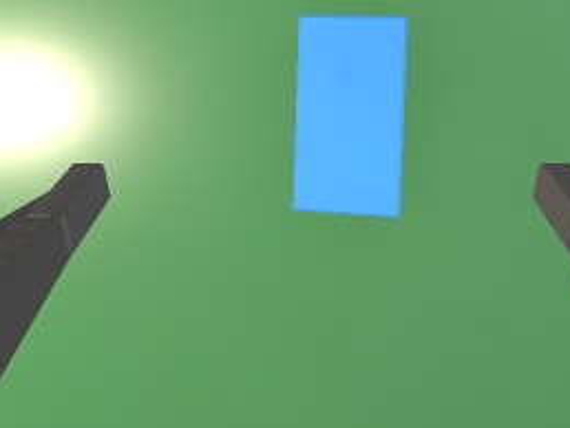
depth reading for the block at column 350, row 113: 19.9 cm
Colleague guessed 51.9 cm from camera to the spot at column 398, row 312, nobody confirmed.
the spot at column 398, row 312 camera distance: 24.3 cm
